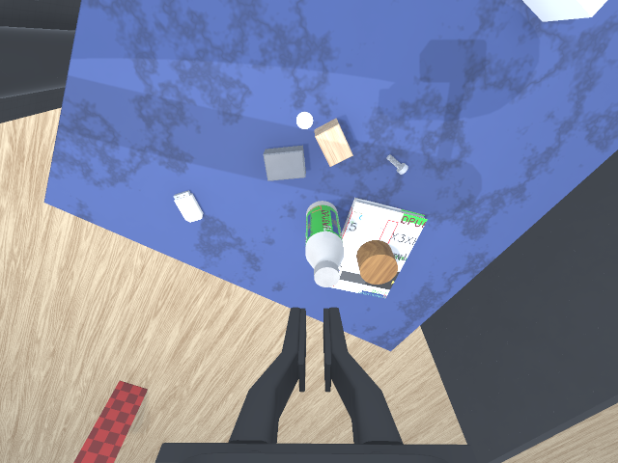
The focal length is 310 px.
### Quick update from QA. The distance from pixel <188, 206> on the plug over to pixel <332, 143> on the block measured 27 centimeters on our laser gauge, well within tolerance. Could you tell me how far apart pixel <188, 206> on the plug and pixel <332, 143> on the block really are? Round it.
27 centimeters.

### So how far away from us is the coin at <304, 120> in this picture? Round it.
About 47 centimeters.

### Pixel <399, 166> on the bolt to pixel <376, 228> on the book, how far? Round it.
About 11 centimeters.

